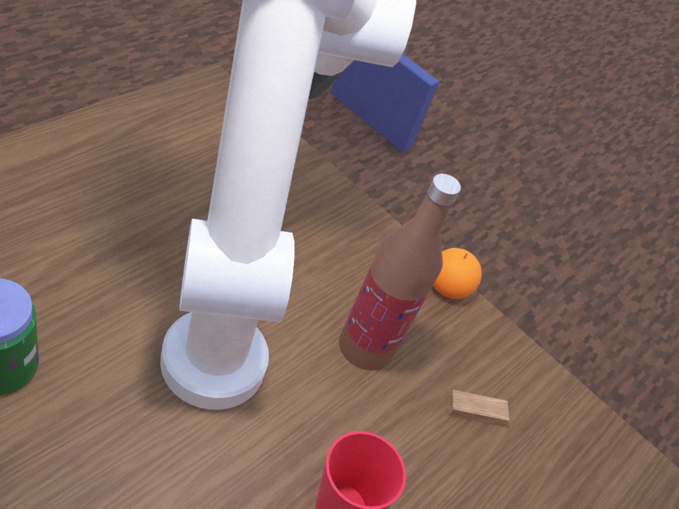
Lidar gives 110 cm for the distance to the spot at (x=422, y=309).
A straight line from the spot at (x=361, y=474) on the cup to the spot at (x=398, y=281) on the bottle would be 22.3 cm long.
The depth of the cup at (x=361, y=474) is 86.6 cm.
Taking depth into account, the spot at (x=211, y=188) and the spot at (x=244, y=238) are 41.6 cm apart.
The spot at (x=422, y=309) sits 110 cm from the camera.
